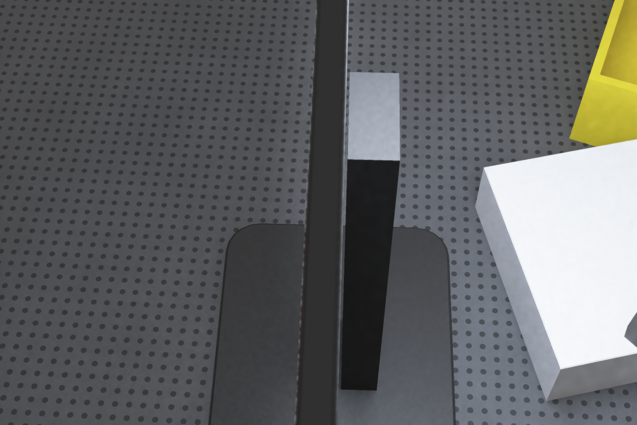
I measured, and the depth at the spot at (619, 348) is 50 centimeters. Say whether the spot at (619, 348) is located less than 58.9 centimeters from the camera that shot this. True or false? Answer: true
